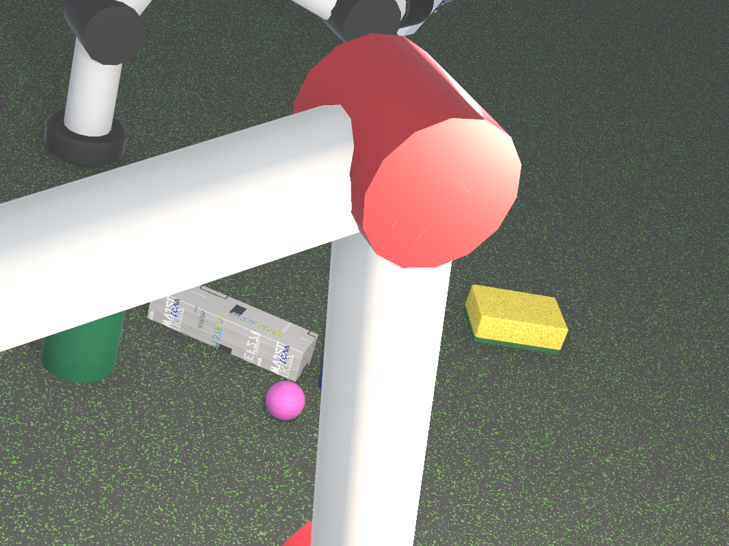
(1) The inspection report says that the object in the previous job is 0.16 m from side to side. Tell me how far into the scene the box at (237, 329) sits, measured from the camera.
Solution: 1.37 m
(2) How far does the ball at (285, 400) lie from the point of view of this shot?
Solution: 1.29 m
